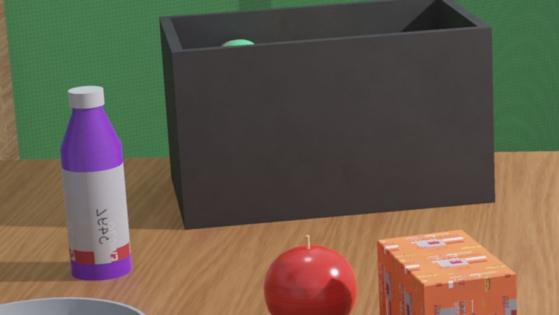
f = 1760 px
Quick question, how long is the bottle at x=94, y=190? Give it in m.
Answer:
0.17 meters.
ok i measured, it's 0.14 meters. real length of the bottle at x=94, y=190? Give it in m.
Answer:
It's 0.14 meters long.
